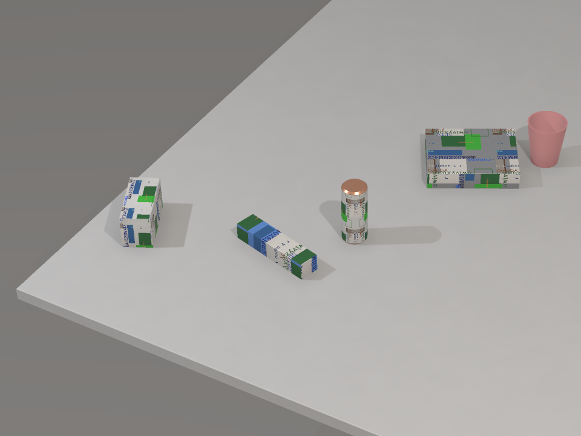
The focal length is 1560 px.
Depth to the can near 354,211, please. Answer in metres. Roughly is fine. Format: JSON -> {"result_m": 3.1}
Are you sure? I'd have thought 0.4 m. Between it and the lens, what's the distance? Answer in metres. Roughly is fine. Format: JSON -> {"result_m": 3.1}
